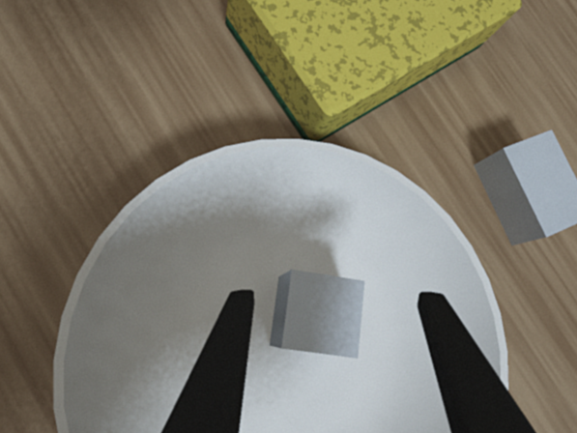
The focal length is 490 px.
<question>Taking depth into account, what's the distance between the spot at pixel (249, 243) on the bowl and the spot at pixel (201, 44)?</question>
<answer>~3.7 inches</answer>
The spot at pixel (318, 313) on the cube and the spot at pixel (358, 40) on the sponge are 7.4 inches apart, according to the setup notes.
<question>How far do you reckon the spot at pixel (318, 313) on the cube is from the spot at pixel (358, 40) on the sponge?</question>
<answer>7.4 inches</answer>
